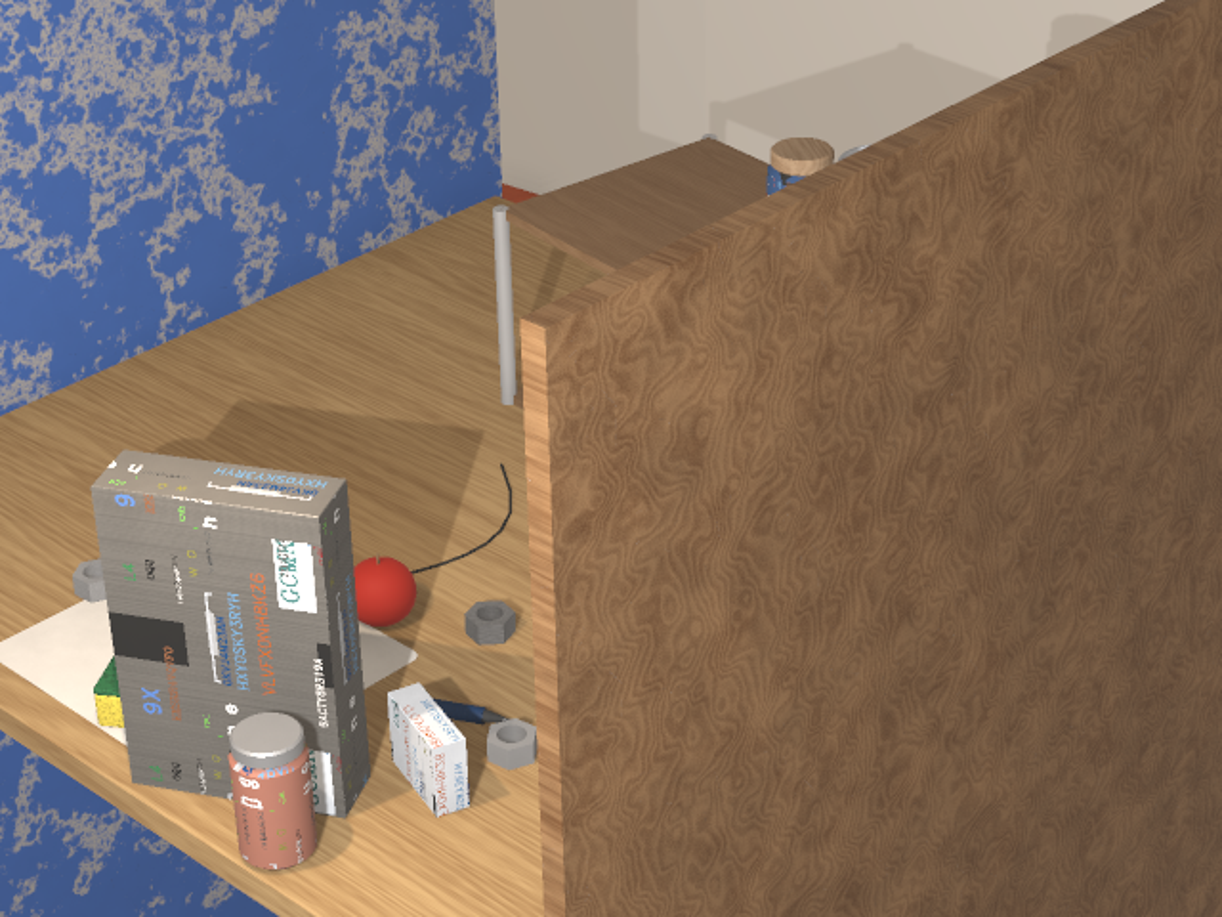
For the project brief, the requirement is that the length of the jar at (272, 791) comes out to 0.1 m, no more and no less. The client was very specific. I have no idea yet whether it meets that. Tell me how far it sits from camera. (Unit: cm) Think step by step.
Real span ~ 12.2 cm
Edge pixels: (264, 713), (279, 869)
Span in the image = sqrt((279 - 264)**2 + (869 - 713)**2) = 157 px
Focal length ~ 2540 px
Distance = focal length * real span / span in the image = 2540 * 12.2 / 157 = 197.4 cm
